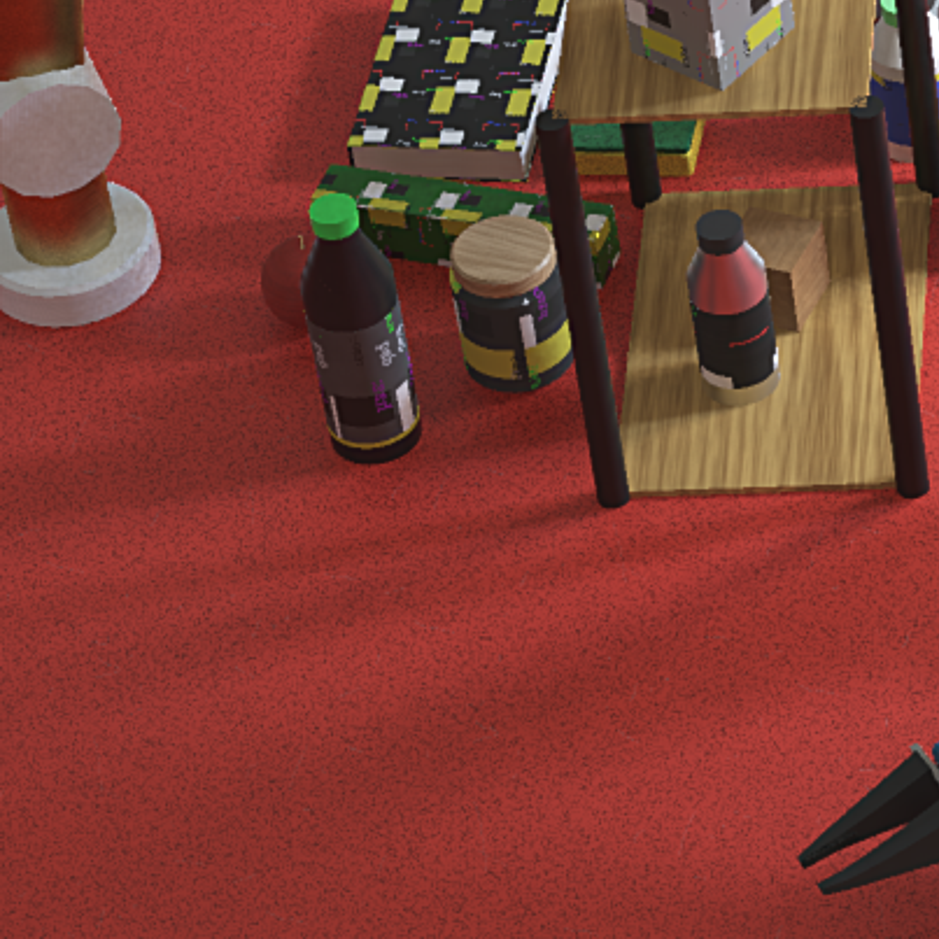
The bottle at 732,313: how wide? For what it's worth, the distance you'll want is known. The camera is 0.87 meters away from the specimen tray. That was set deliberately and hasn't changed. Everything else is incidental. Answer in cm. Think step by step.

Distance ≈ 427.1 cm
Edge pixels: (693, 312), (769, 301)
Size in pixels = √((769 − 693)² + (312 − 301)²) = 77 px
Focal length ≈ 6680 px
True size = distance × size in pixels ÷ focal length = 427.1 × 77 ÷ 6680 = 4.9 cm
